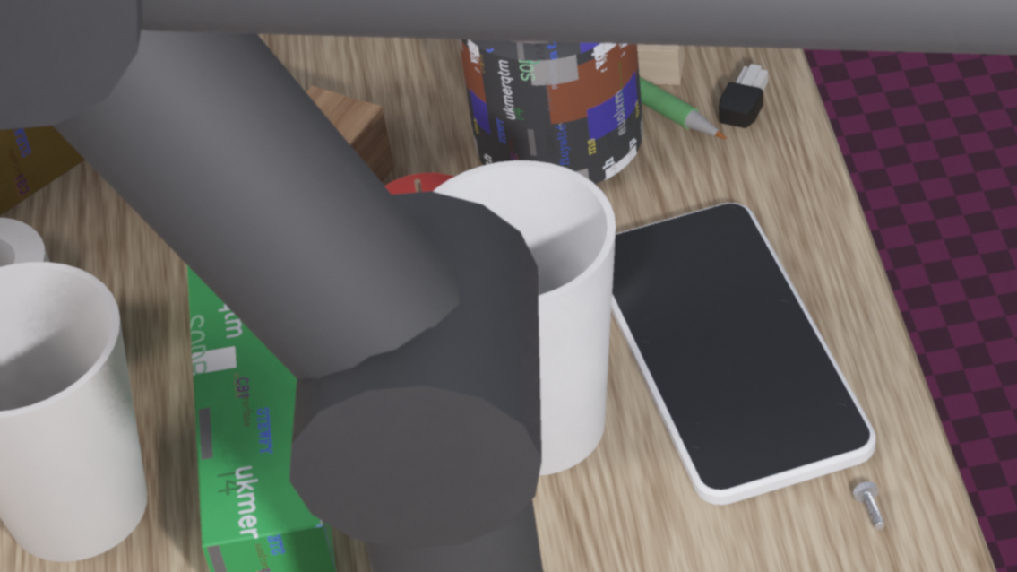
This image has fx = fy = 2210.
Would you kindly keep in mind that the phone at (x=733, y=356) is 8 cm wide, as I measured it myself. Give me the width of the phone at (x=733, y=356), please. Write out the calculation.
Real size = 8.0 cm (your figure)
There's nothing to calculate: the width is 8.0 cm.
